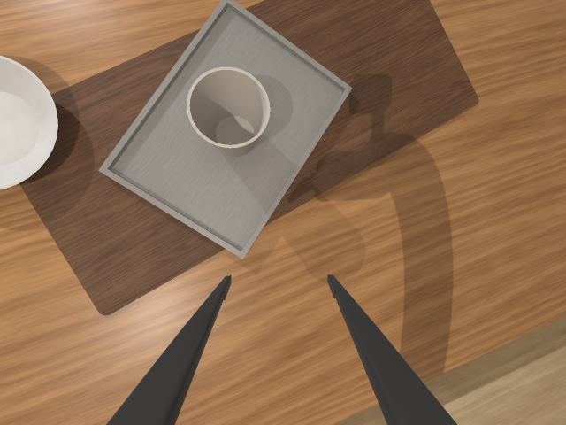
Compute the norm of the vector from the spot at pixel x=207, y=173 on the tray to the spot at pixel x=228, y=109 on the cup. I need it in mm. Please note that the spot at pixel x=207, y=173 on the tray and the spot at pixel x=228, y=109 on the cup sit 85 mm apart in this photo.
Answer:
85 mm
